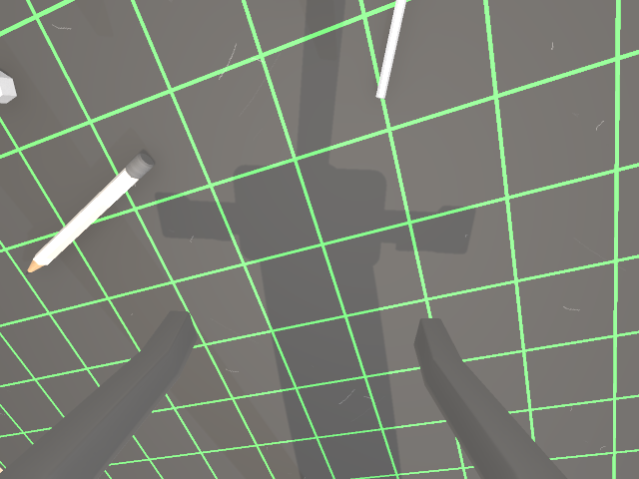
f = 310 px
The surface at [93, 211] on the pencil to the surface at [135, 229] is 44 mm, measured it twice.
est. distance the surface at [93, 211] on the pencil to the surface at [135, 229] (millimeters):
44
